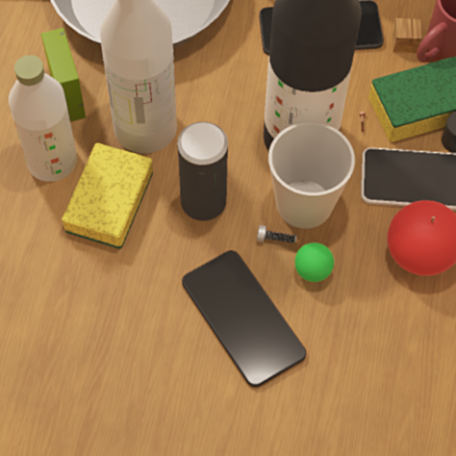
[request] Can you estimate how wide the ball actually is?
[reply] Something like 1.6 in.
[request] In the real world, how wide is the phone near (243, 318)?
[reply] About 2.9 in across.
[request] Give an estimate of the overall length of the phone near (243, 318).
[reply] Approximately 5.9 in.
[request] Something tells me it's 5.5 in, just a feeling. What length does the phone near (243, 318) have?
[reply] 5.9 in end to end.
